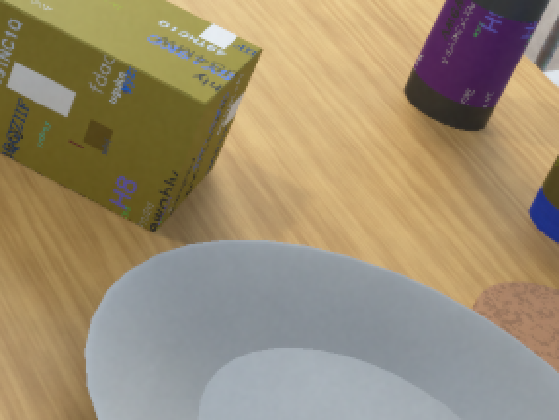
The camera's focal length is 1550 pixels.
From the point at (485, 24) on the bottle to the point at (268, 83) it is 12 cm.
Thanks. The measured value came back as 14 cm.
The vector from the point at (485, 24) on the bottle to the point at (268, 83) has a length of 14 cm.
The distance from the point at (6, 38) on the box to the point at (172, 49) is 8 cm.
